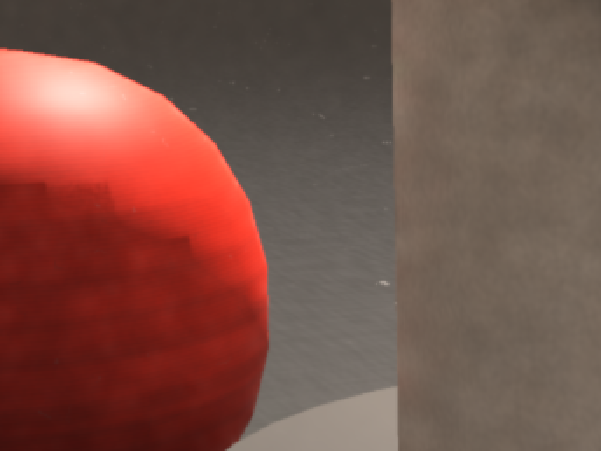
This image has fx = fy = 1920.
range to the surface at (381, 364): 40 centimetres
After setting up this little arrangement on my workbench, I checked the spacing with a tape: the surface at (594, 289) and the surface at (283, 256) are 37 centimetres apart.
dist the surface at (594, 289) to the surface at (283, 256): 37 centimetres
